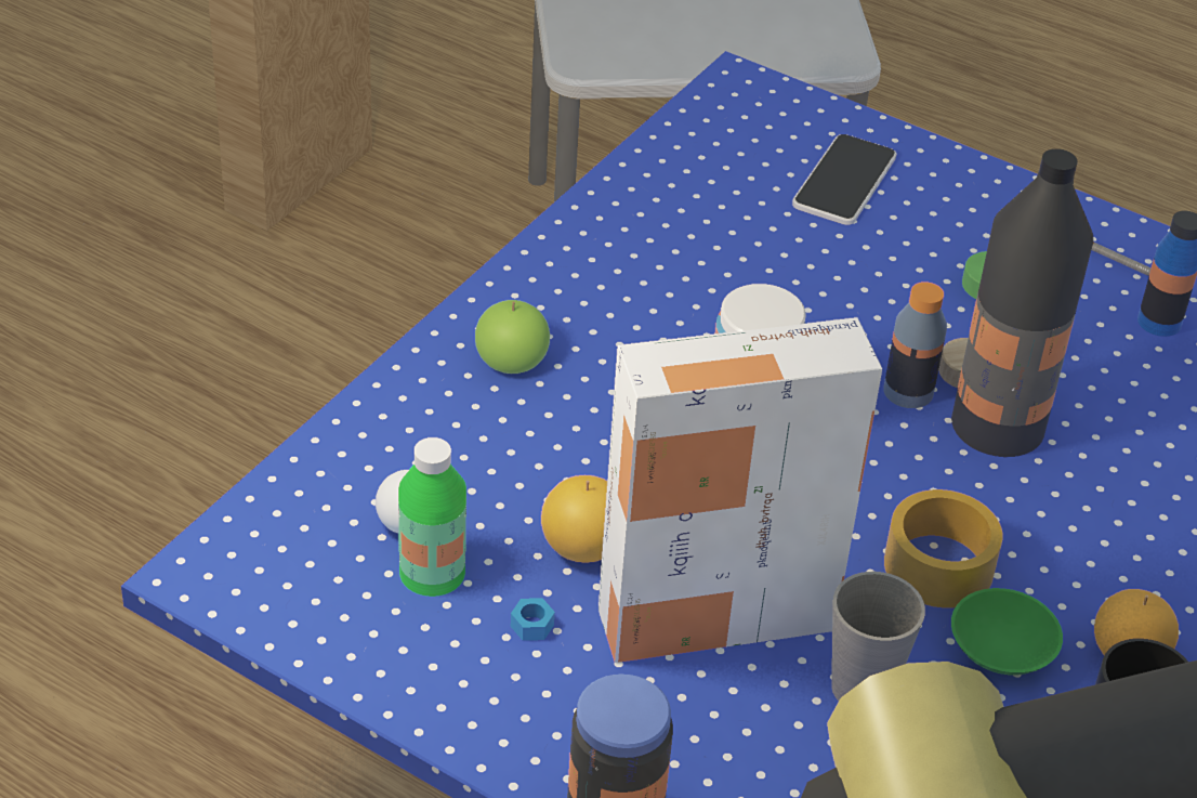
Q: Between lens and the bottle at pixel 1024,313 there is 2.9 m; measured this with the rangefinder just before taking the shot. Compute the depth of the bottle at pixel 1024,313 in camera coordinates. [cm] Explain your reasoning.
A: Depth ≈ 290.0 cm (as stated)
So the depth is 290.0 cm.
